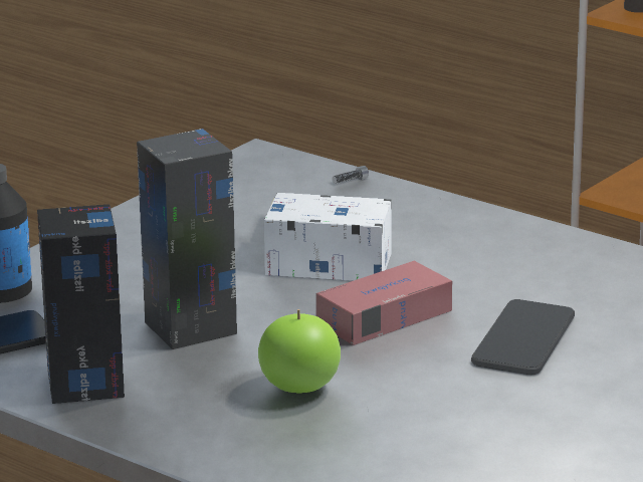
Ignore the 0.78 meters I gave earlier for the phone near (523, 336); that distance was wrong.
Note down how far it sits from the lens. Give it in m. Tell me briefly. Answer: The distance between the lens and the phone near (523, 336) is 2.3 meters.
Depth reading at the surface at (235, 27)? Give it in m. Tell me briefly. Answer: The surface at (235, 27) has a depth from the camera of 5.43 meters.
